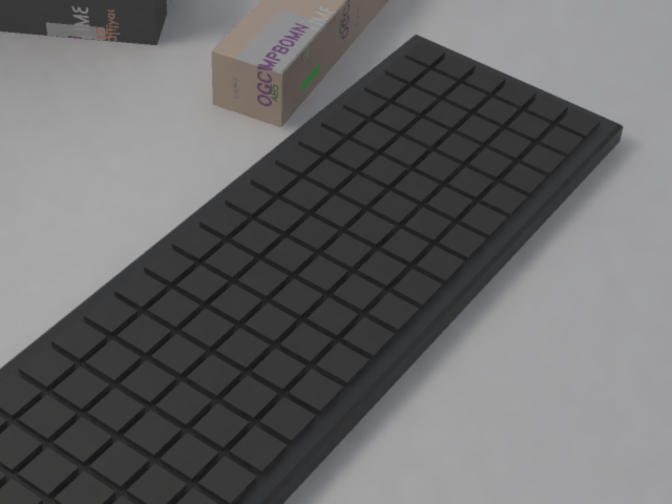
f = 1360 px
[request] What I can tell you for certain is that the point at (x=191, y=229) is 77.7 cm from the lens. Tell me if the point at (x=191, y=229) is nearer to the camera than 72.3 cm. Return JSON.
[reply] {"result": false}
